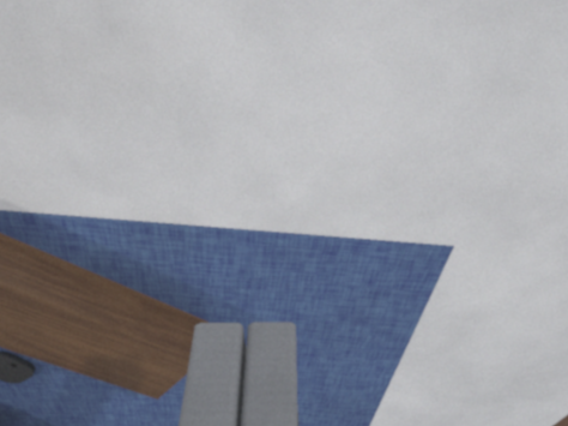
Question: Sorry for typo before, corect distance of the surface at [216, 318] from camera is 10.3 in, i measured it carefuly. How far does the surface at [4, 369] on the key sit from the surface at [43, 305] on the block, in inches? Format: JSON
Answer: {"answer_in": 4.4}

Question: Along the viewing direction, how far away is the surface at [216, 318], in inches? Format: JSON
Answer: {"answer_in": 10.3}

